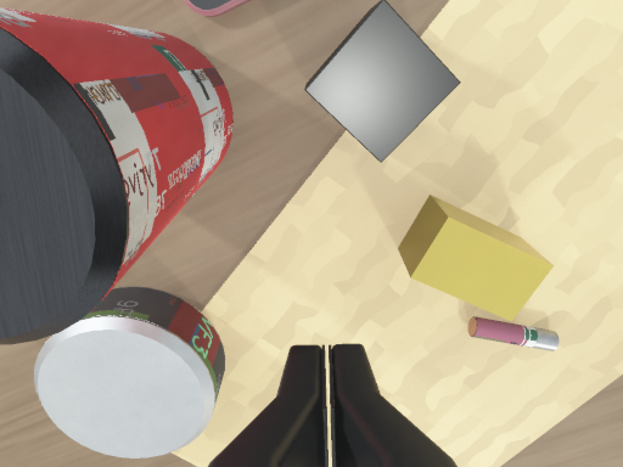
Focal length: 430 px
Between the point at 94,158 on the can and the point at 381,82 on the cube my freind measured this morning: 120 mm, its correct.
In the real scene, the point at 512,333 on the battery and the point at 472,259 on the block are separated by 77 mm, point to point.
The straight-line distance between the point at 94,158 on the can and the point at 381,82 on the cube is 120 mm.
